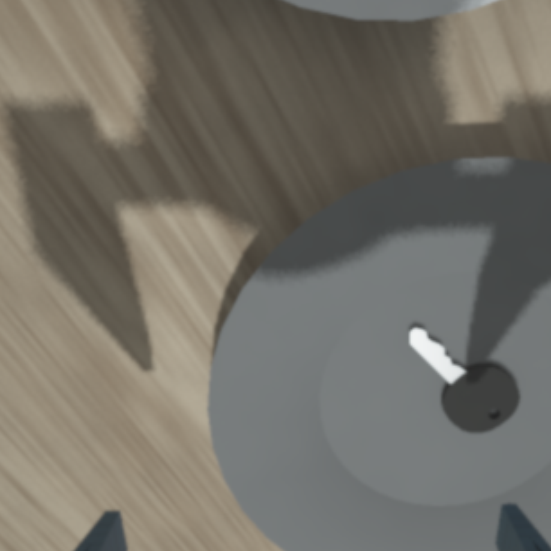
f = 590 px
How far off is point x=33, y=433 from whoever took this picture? 20.5 centimeters, roughly.
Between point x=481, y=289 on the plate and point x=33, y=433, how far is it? roughly 15.6 centimeters
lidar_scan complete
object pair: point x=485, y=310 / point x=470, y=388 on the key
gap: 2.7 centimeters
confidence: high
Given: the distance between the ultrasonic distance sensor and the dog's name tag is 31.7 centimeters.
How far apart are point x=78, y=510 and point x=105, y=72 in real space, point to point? Straight line: 15.5 centimeters.
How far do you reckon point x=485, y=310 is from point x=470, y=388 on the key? It comes to 2.7 centimeters.
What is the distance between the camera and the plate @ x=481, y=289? 18.1 centimeters from the camera.
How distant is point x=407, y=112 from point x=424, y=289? I get 5.2 centimeters.
